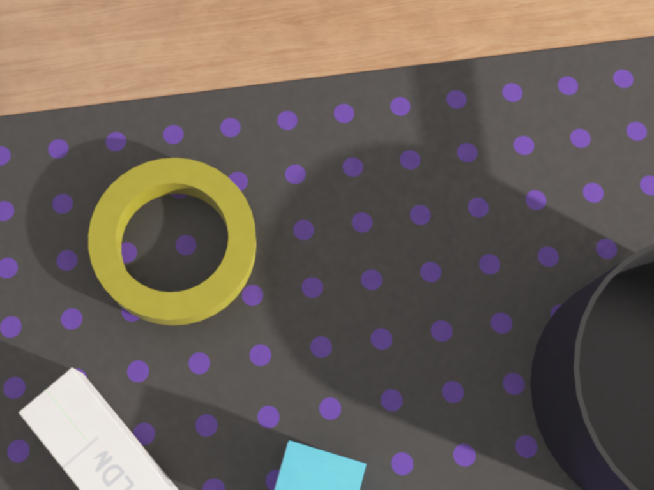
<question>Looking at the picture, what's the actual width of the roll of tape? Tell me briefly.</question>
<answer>Looks like 0.112 meters.</answer>
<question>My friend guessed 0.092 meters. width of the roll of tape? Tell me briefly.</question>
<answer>Close to 0.112 meters.</answer>
